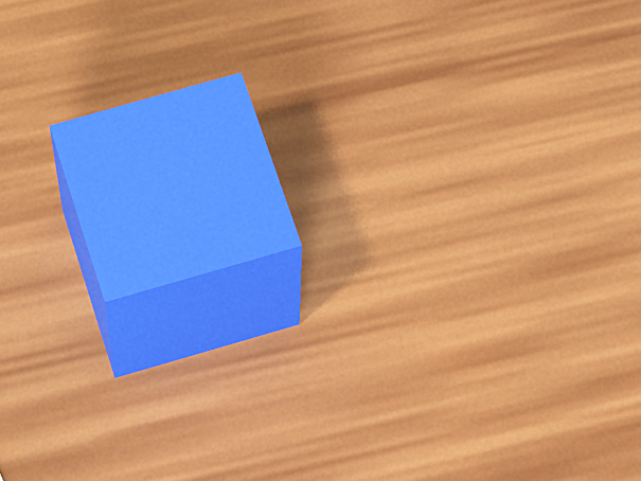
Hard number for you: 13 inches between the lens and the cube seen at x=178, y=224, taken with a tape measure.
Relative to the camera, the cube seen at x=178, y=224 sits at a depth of 13 inches.
